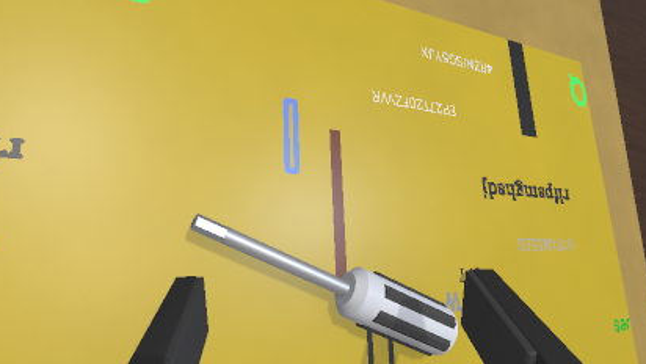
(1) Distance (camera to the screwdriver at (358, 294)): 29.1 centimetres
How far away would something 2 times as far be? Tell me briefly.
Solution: Going by the figure you gave, it's 58.2 centimetres.
